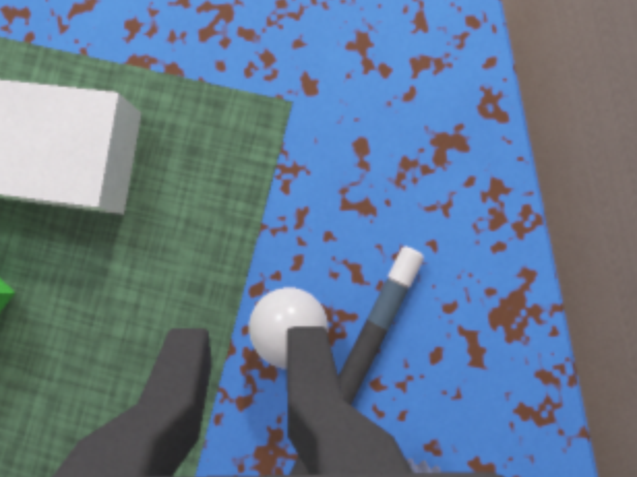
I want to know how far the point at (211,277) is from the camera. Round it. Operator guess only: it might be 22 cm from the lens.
19 cm.
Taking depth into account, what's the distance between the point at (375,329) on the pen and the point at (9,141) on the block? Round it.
15 cm.
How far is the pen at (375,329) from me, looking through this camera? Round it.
18 cm.
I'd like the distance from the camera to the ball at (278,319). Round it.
16 cm.
